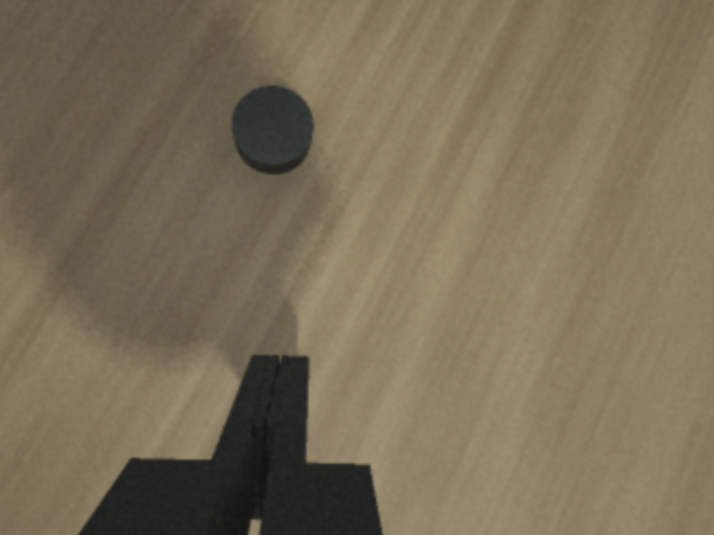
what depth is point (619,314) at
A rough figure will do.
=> 0.19 m.
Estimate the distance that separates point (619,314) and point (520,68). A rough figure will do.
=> 0.1 m.
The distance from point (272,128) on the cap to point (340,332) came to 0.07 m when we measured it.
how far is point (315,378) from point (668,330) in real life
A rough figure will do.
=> 0.12 m.
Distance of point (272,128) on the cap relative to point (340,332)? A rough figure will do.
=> 0.07 m.
